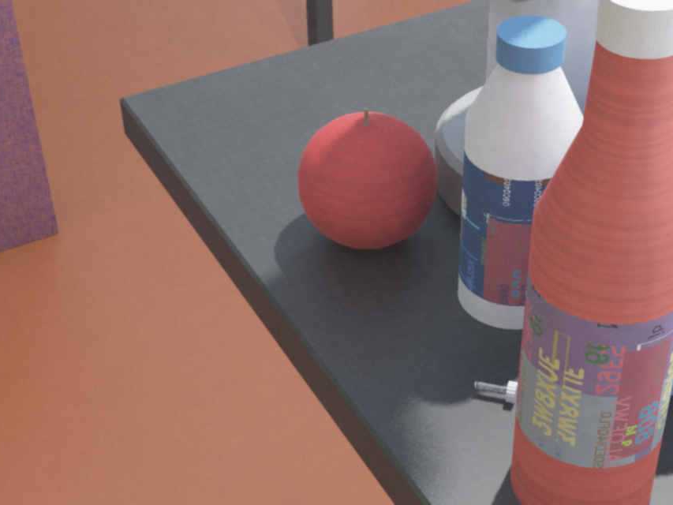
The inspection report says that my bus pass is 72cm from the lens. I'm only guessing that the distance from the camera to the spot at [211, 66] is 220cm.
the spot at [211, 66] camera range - 247cm
